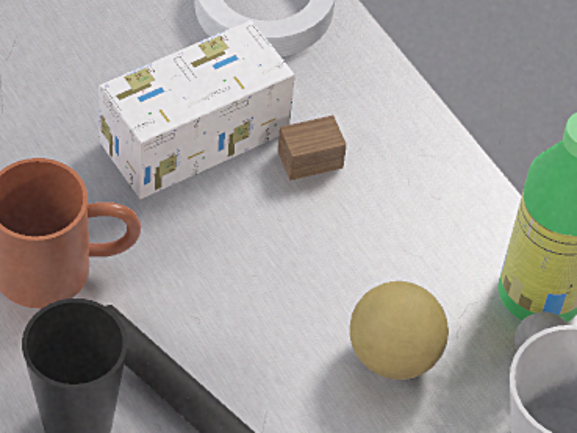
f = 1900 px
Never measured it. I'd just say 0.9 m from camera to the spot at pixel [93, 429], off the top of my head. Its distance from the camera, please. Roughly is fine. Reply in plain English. Estimated at 1.2 m.
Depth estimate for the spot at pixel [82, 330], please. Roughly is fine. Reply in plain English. It's 1.2 m away.
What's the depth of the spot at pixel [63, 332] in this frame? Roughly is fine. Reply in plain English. I'd say 1.2 m.
